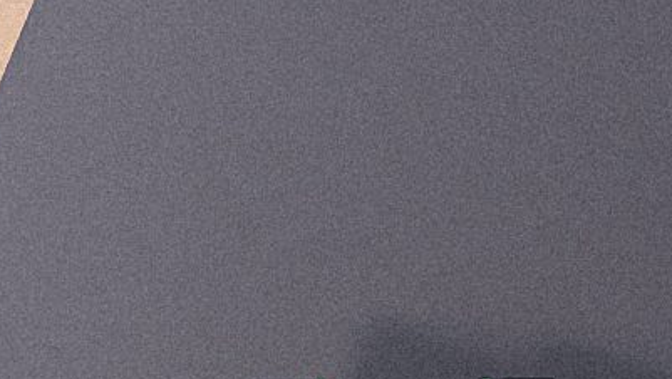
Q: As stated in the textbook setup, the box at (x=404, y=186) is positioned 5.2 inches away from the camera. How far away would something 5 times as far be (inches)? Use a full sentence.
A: That would be 26 inches.
